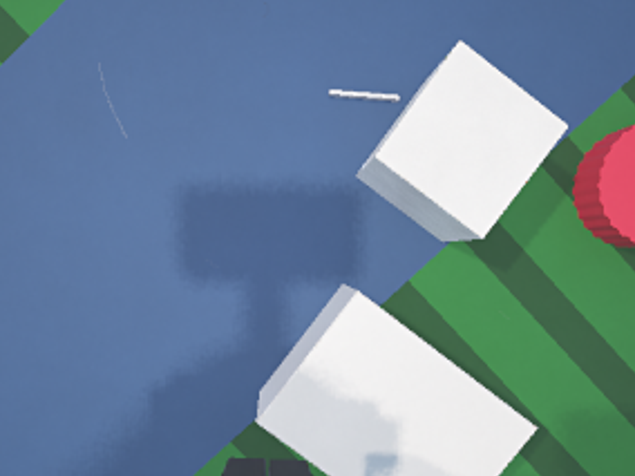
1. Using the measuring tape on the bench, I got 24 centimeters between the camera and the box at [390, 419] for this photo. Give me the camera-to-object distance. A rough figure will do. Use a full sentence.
The camera sees the box at [390, 419] at a depth of 24 centimeters.
